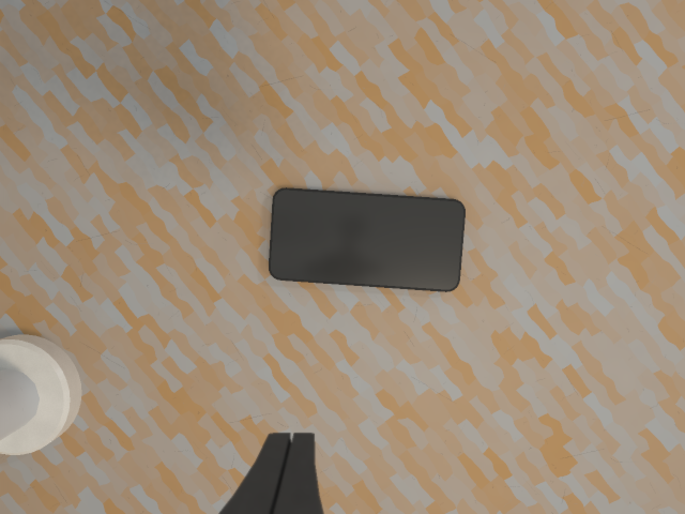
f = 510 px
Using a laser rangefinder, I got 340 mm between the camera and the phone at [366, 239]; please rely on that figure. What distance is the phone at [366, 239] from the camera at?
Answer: 340 mm
